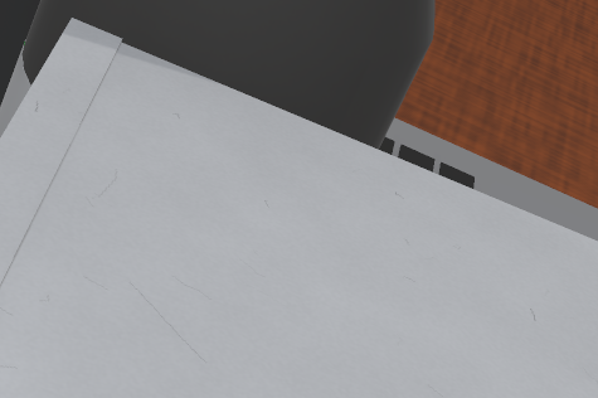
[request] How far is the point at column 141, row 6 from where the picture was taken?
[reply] 0.301 metres.
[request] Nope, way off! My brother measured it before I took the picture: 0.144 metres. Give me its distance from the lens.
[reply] 0.144 metres.
